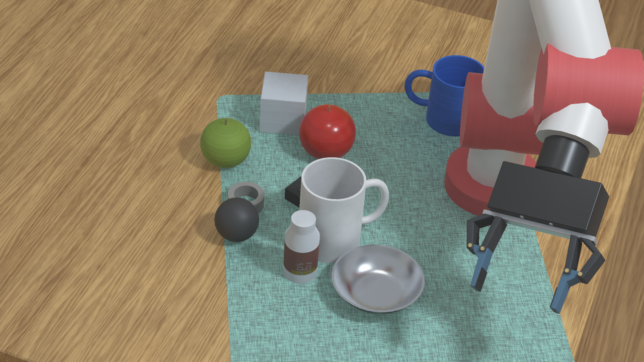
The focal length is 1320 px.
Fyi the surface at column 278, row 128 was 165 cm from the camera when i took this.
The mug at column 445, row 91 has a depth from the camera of 163 cm.
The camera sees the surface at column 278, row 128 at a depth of 165 cm.
